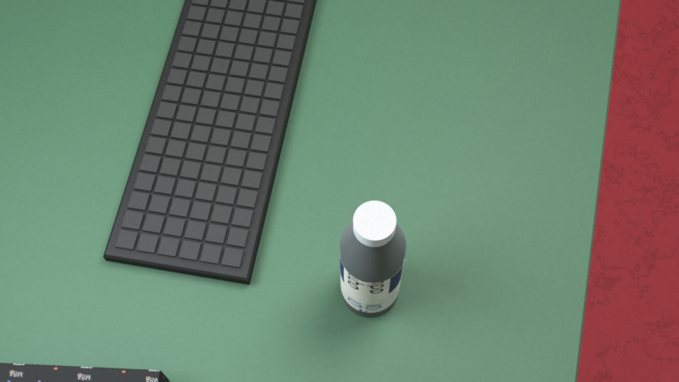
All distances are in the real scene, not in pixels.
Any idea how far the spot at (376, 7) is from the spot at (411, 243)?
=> 0.26 m
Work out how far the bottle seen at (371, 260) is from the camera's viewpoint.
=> 0.599 m
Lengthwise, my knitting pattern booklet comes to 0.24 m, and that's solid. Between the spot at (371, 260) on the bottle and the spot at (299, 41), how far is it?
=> 0.297 m
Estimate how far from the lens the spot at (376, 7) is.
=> 0.847 m
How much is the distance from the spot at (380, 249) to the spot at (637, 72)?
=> 1.496 m
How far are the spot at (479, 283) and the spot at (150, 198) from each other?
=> 0.302 m
